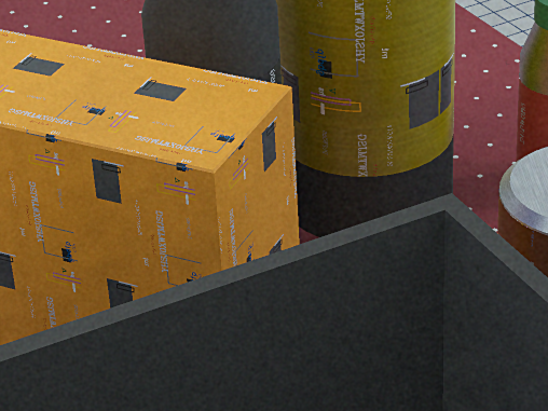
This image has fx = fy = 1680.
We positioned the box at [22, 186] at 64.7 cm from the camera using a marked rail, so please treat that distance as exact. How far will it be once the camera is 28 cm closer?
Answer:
36.7 cm.
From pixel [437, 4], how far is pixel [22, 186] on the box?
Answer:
Approx. 24.2 cm.
